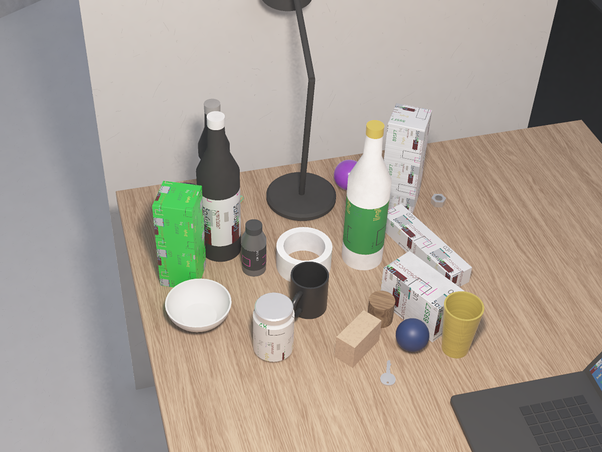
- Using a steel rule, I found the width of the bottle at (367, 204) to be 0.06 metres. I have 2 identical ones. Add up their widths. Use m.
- Going by the figure you gave, it's 0.12 metres.
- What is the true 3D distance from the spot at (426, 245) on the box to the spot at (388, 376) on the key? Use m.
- It comes to 0.24 metres.
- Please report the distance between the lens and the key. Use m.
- The depth is 1.22 metres.
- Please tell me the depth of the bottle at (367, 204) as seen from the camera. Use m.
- Depth: 1.28 metres.
